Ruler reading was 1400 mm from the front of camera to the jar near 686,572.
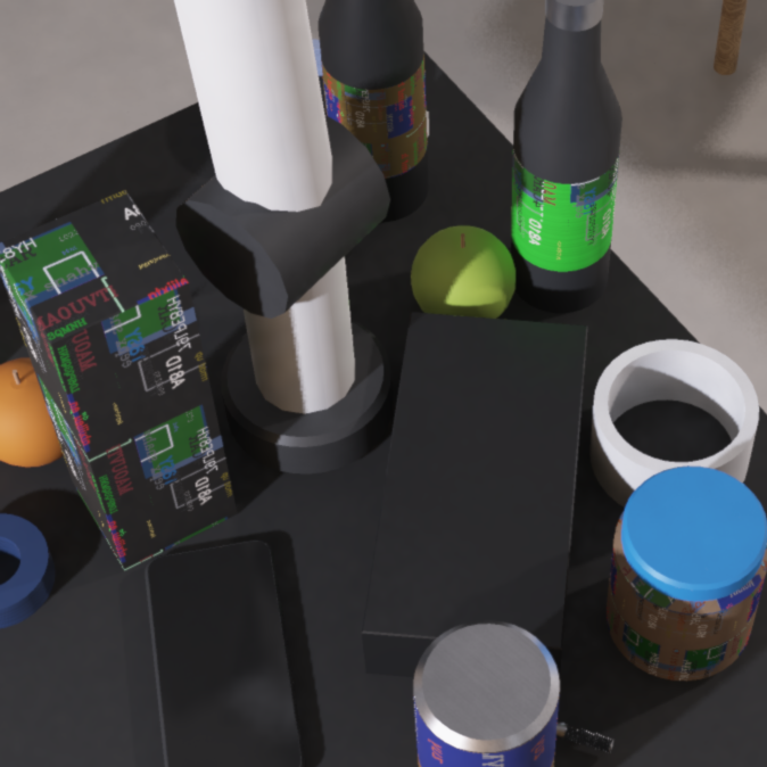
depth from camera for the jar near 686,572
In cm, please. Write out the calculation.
Distance ≈ 140.0 cm (given)
There's nothing to calculate: the depth is 140.0 cm.
